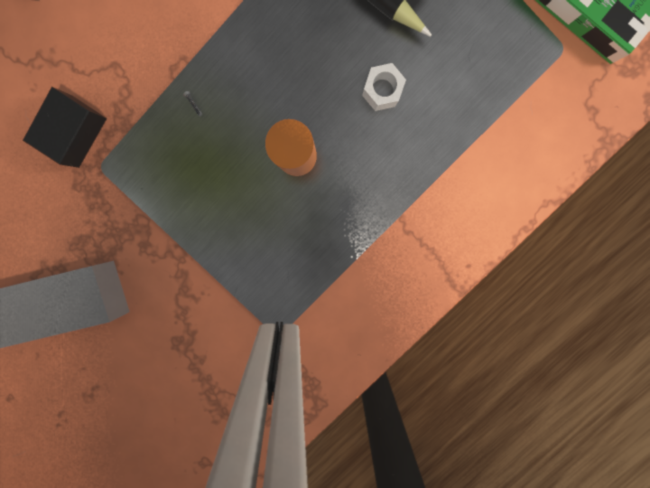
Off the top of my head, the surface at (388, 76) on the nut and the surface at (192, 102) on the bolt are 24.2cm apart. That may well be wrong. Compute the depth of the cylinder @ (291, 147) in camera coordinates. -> The depth is 25.2cm.
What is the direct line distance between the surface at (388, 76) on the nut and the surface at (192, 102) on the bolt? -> About 18cm.
